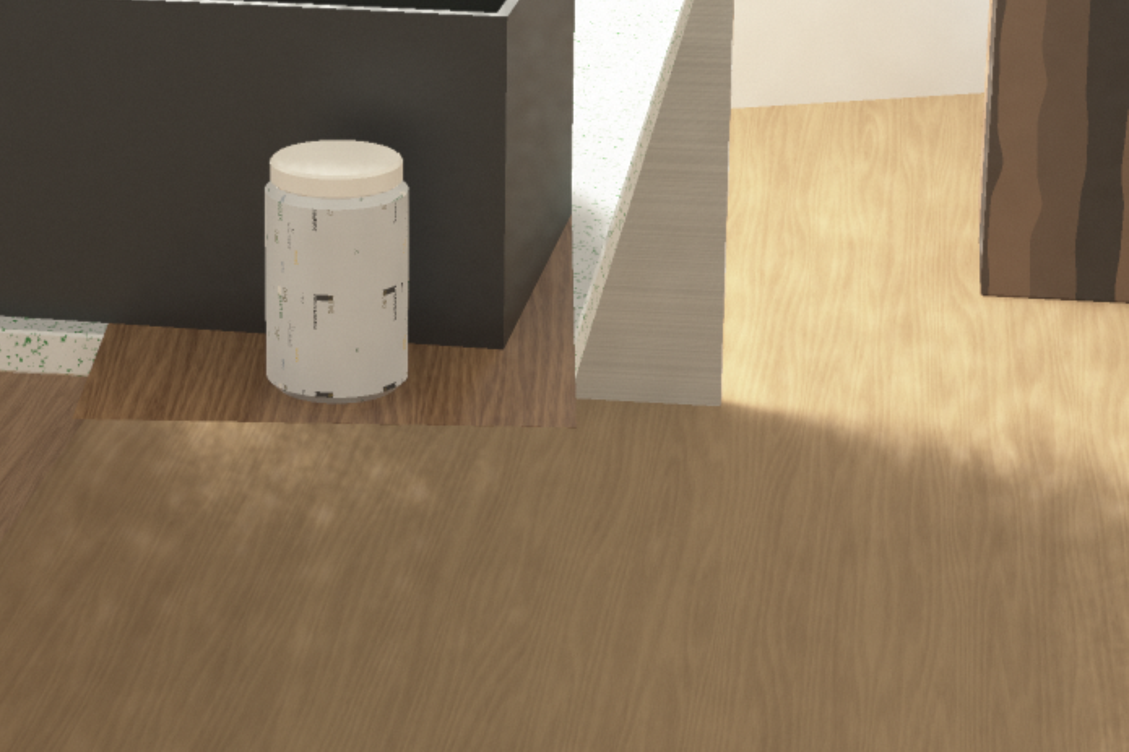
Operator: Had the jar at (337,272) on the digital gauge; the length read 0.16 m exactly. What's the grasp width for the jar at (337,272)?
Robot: 0.09 m wide.
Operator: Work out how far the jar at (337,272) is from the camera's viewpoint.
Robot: The camera is 2.03 m from the jar at (337,272).
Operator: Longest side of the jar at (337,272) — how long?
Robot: It's 0.16 m long.
